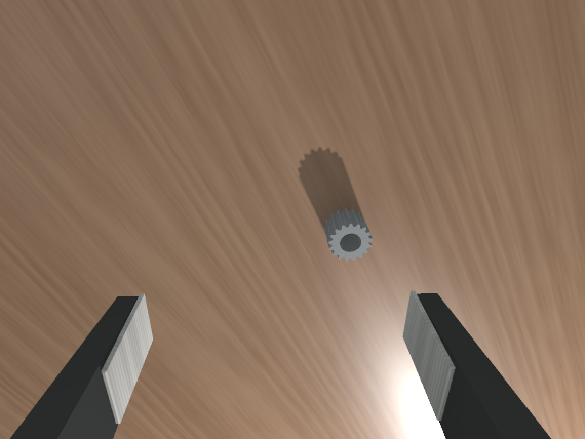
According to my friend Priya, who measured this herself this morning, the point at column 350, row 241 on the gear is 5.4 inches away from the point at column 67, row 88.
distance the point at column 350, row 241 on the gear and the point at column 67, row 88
That's given as 5.4 inches.
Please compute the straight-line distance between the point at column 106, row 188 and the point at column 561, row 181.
It comes to 8.2 inches.
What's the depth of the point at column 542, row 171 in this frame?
That's 7.2 inches.
